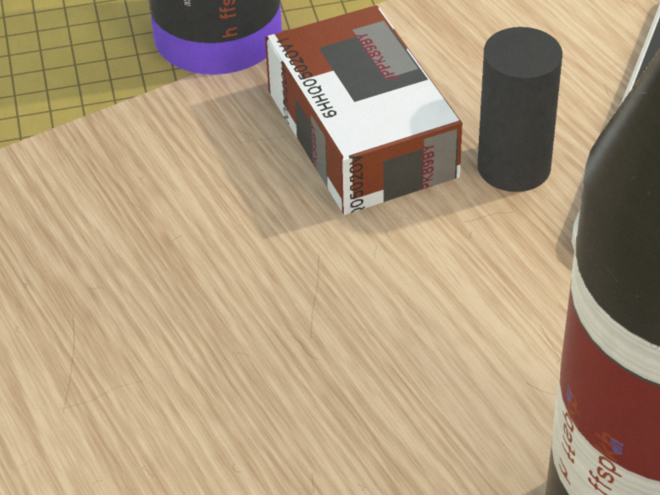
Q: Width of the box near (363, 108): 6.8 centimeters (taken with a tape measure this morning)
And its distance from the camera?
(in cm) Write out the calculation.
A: True size = 6.8 cm, as given
Edge pixels: (300, 144), (423, 69)
Size in pixels = sqrt((423 - 300)**2 + (144 - 69)**2) = 144 px
Focal length ~ 1600 px
Distance = focal length * true size / size in pixels = 1600 * 6.8 / 144 = 75.6 cm
